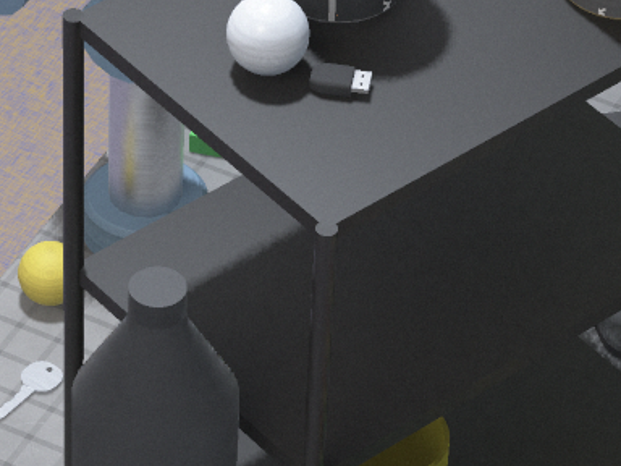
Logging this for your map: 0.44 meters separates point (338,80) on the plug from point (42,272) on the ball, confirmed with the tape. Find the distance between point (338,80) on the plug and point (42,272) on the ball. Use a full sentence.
Point (338,80) on the plug and point (42,272) on the ball are 0.44 meters apart.
